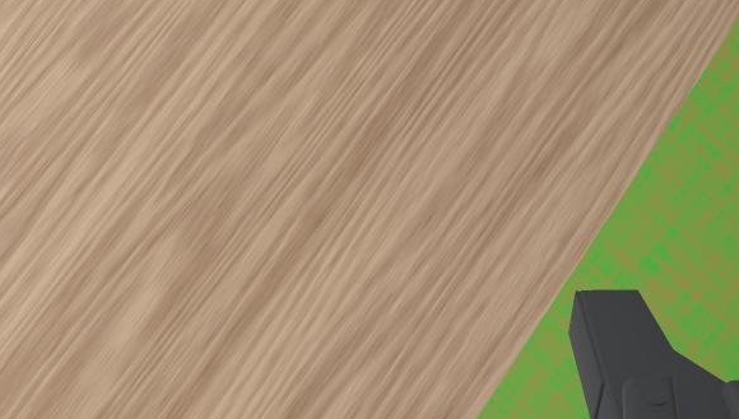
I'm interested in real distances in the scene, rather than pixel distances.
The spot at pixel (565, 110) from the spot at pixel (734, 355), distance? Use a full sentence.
In the real scene, the spot at pixel (565, 110) and the spot at pixel (734, 355) are separated by 3.3 inches, point to point.
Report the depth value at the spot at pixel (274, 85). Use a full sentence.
The distance from the camera to the spot at pixel (274, 85) is 9.2 inches.
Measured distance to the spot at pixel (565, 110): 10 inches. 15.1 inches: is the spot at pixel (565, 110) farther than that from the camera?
No
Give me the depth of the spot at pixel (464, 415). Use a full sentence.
The distance between the lens and the spot at pixel (464, 415) is 9.5 inches.
